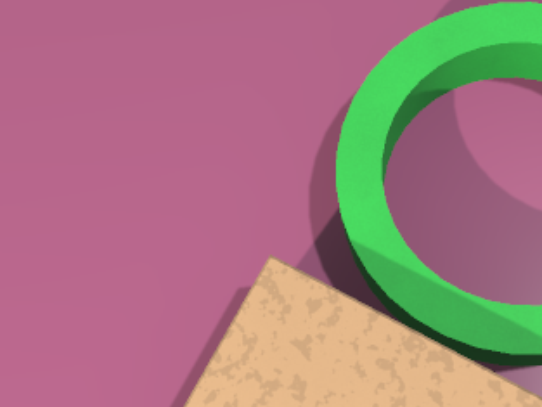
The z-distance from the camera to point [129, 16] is 315 millimetres.
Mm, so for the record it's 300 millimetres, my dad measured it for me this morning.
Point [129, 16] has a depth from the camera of 300 millimetres.
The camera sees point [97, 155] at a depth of 287 millimetres.
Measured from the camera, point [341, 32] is 289 millimetres away.
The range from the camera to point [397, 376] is 224 millimetres.
